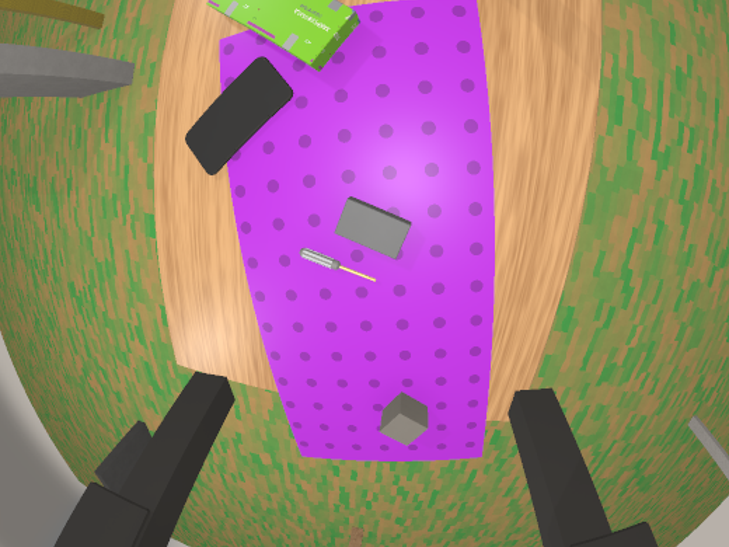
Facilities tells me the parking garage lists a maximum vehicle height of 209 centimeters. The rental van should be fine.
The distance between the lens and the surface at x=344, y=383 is 48 centimeters.
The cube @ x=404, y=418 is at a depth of 42 centimeters.
